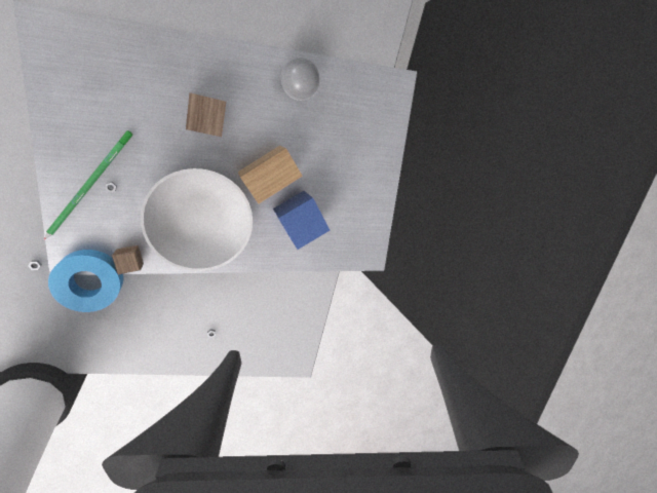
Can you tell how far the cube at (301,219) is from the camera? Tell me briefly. Estimated at 42.8 centimetres.
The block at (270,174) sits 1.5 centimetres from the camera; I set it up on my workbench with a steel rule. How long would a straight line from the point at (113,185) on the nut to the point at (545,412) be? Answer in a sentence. It's about 215 centimetres.
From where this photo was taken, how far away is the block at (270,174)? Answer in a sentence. That 1.5 centimetres doesn't fit this picture. I'd estimate 40.5 centimetres.
